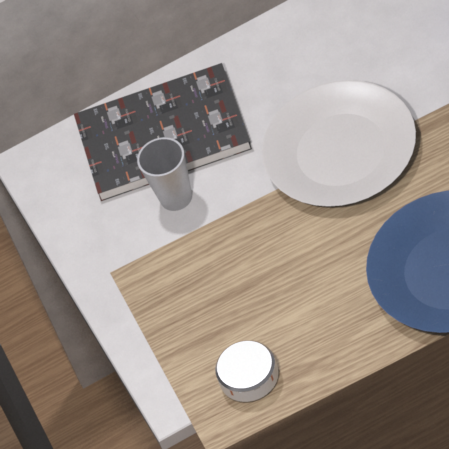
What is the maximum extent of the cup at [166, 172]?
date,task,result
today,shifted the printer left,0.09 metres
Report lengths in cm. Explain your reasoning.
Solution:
Distance from the camera ≈ 424.2 cm
Edges: (151, 141), (188, 203)
Apparent size = √((188 − 151)² + (203 − 141)²) = 72 px
Focal length ≈ 2900 px
Physical size = distance from the camera × apparent size / focal length = 424.2 × 72 / 2900 = 10.5 cm
